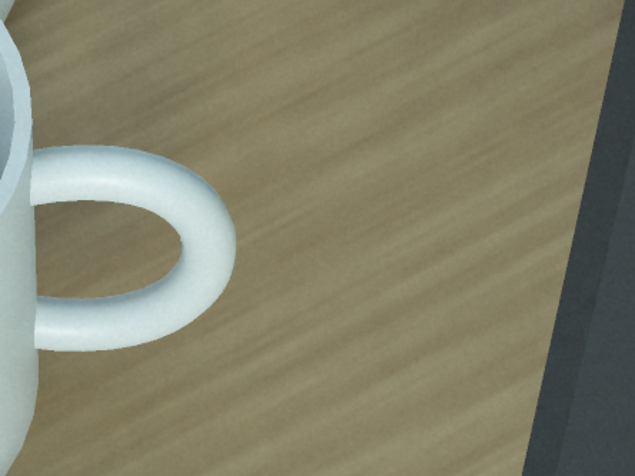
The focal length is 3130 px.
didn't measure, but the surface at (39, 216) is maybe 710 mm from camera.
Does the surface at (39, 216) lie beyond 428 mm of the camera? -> Yes
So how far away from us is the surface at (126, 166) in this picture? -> 546 mm
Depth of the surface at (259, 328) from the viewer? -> 615 mm
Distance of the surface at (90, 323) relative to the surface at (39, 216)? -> 50 mm
